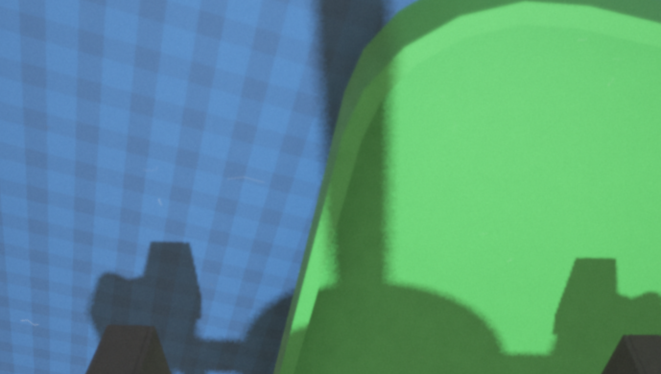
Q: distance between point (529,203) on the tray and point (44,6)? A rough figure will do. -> 0.12 meters
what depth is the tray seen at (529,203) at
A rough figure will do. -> 0.14 meters
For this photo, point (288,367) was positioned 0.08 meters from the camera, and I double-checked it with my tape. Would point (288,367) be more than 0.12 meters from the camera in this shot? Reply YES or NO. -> NO
